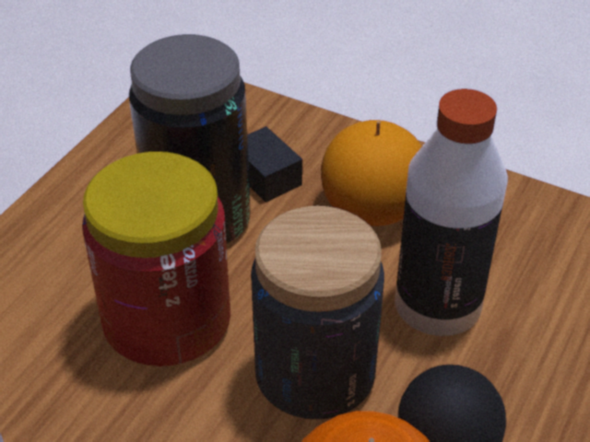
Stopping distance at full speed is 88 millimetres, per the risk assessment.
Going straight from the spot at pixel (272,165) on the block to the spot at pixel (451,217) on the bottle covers 178 millimetres.
